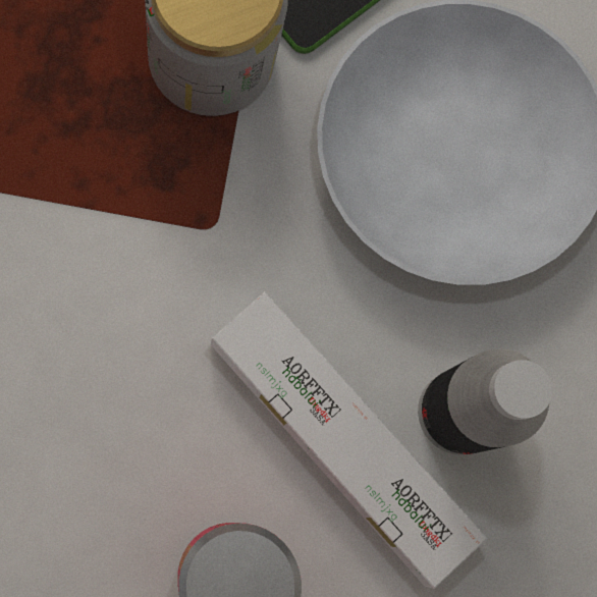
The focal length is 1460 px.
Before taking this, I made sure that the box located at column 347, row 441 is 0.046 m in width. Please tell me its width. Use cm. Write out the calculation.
Real size ≈ 4.6 cm (your figure)
There's nothing to calculate: the width is 4.6 cm.
